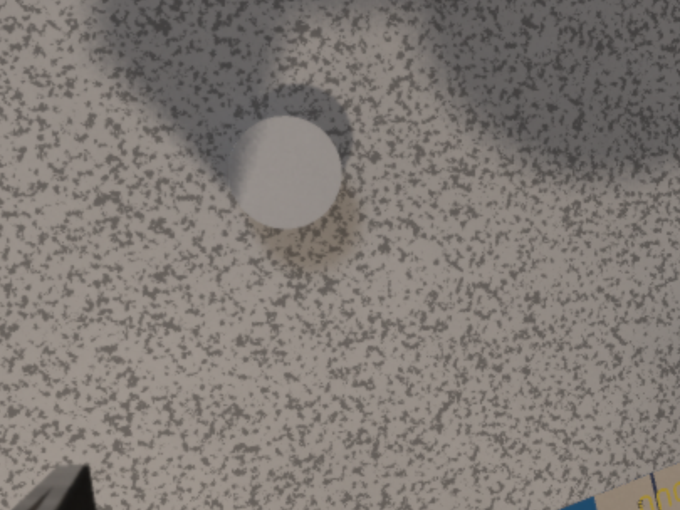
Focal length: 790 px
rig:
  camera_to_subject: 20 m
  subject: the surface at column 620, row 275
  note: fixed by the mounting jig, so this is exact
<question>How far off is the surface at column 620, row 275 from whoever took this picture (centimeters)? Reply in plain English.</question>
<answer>I think there's been a mix-up: it looks like 19.7 cm, not 20 m.</answer>
